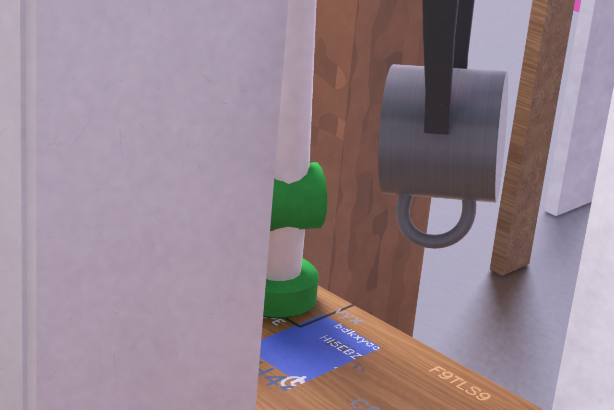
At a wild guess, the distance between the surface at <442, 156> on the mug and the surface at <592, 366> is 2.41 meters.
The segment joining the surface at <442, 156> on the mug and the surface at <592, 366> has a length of 1.86 meters.
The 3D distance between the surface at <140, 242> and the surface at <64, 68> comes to 0.14 meters.
